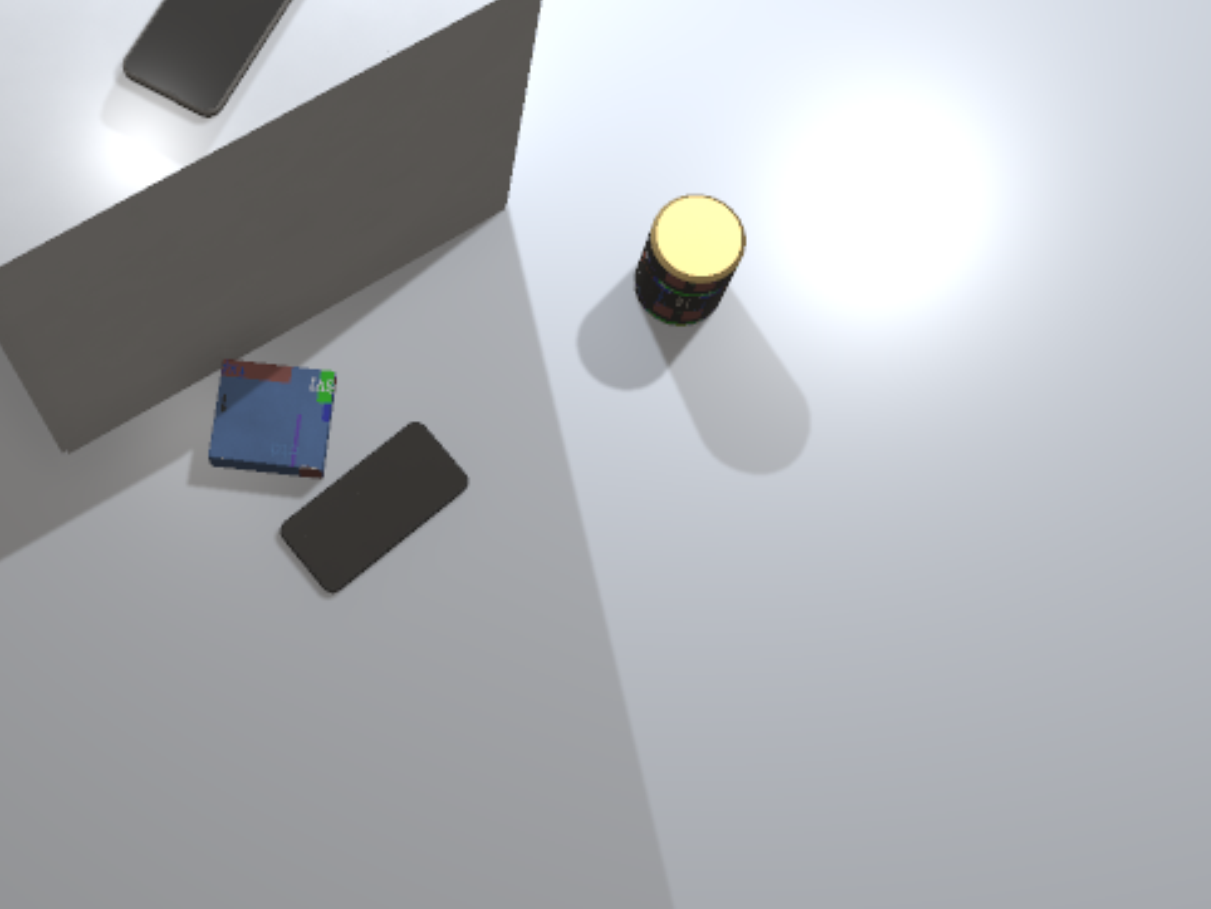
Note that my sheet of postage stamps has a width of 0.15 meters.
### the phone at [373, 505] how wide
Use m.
0.07

